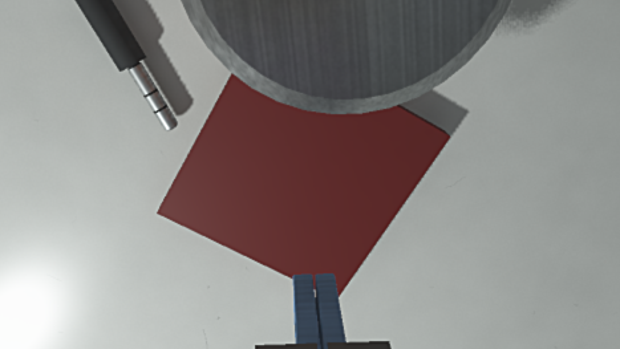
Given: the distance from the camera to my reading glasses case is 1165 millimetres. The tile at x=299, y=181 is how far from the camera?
233 millimetres
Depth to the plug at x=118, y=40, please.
204 millimetres
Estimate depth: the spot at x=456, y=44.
102 millimetres
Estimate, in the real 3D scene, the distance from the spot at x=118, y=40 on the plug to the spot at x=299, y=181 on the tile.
92 millimetres
